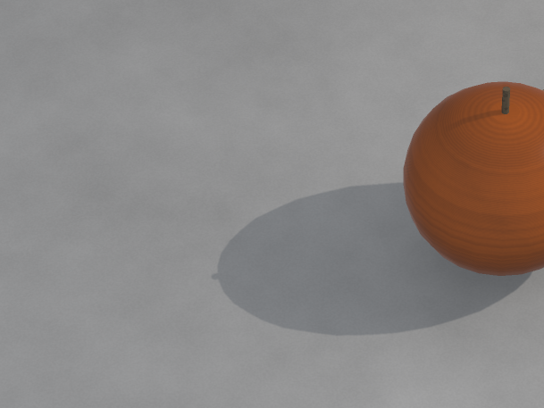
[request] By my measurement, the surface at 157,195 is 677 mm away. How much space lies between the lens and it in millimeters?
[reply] 677 mm
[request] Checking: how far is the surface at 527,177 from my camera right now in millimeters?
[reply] 609 mm
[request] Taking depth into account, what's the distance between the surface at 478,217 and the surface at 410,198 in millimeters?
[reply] 27 mm
